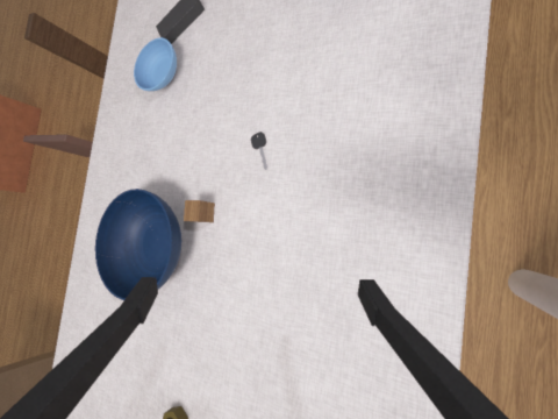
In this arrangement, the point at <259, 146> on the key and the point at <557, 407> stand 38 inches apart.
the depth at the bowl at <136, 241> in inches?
roughly 15.2 inches
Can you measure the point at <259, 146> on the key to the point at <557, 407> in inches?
38 inches
